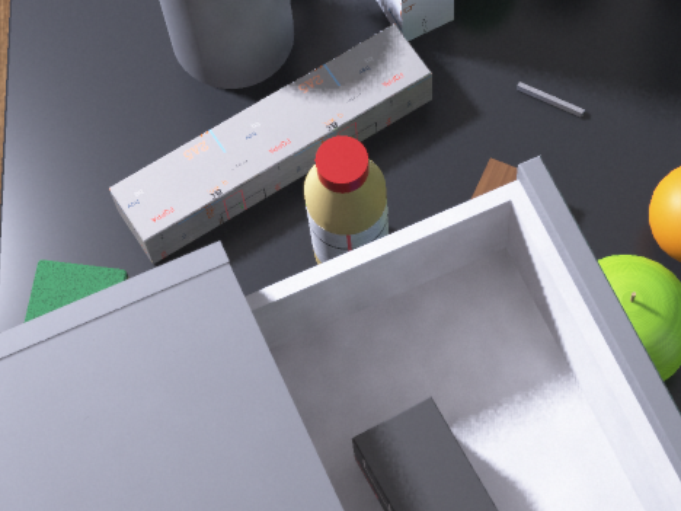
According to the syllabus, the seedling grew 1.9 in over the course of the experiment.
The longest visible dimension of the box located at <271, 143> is 8.4 in.
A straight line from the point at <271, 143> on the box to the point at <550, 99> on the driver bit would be 7.4 in long.
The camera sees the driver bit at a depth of 43.4 in.
